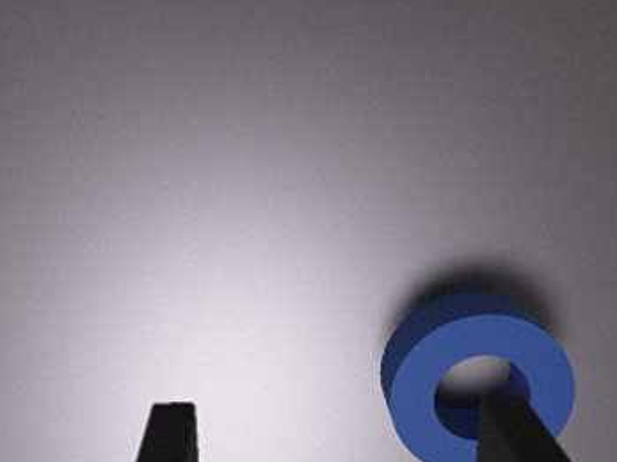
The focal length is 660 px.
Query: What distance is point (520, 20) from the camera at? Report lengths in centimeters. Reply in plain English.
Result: The depth at point (520, 20) is 20.9 cm.
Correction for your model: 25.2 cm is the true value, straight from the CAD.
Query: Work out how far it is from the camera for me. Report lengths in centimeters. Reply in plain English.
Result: The camera sees point (520, 20) at a depth of 25.2 cm.
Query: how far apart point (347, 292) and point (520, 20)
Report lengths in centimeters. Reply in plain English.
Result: From point (347, 292) to point (520, 20) it is 12.4 cm.
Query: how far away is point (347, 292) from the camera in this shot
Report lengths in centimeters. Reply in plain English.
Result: Point (347, 292) is at a depth of 28 cm.
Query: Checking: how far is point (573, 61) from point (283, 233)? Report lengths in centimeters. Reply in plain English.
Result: Measured in 3D, the distance from point (573, 61) to point (283, 233) is 12.8 cm.
